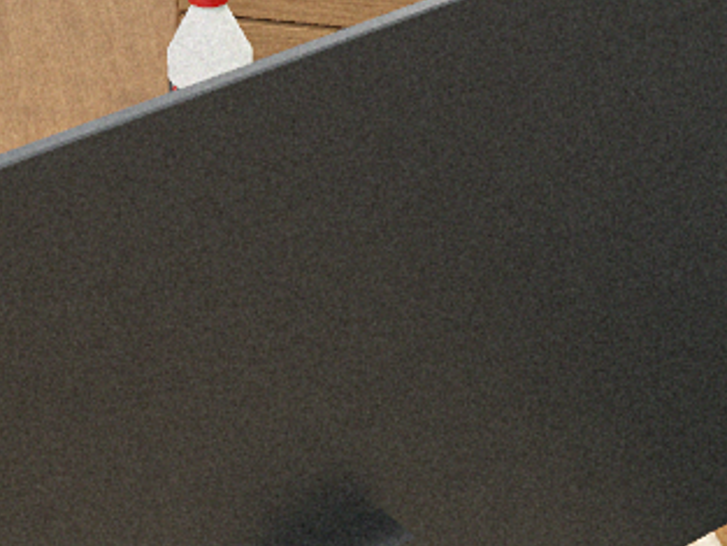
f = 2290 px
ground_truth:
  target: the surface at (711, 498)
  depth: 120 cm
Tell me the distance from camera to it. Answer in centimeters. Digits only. 120
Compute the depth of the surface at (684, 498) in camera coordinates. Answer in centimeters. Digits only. 118.2
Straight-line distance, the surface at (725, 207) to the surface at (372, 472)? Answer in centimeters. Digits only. 22
